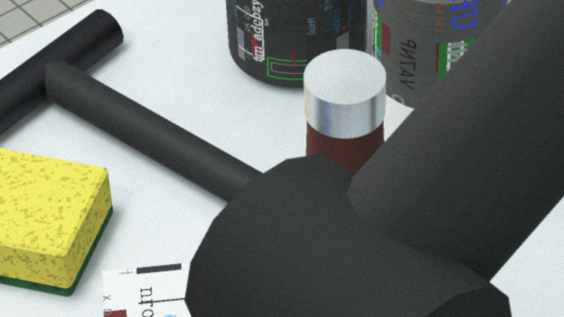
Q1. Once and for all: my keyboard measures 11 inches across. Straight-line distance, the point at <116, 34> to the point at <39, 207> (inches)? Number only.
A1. 6.6

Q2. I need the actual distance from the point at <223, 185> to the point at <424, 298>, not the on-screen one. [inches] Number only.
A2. 23.7

